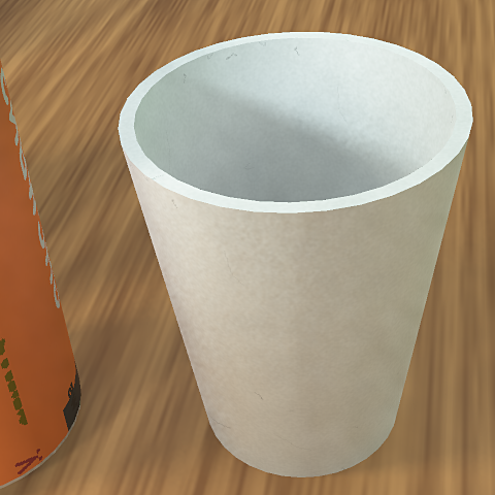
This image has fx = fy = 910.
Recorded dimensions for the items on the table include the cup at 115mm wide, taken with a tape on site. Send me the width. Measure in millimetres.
115mm
